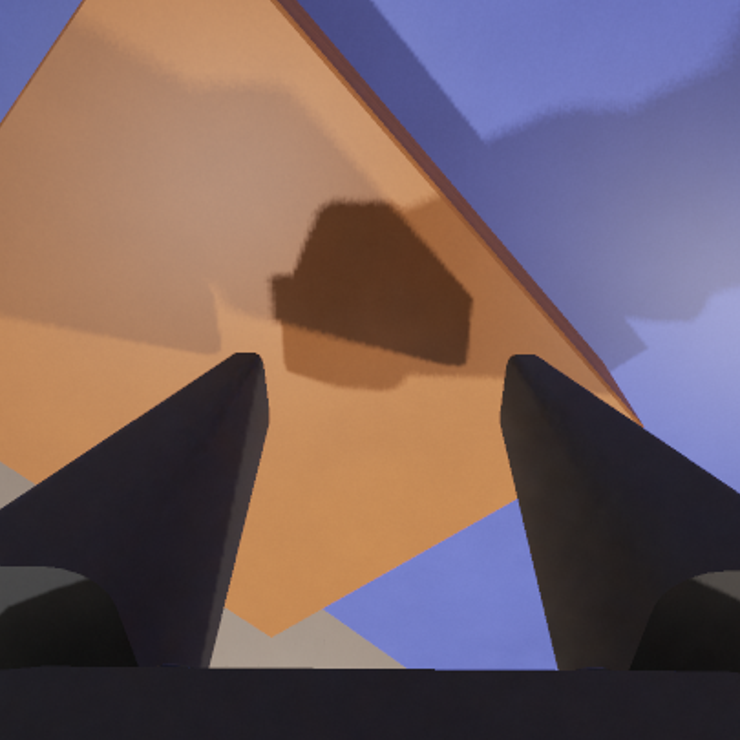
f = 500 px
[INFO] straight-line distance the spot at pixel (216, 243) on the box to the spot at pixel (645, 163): 103 millimeters
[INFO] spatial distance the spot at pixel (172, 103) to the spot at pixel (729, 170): 127 millimeters
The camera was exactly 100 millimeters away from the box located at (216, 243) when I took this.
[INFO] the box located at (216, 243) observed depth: 100 millimeters
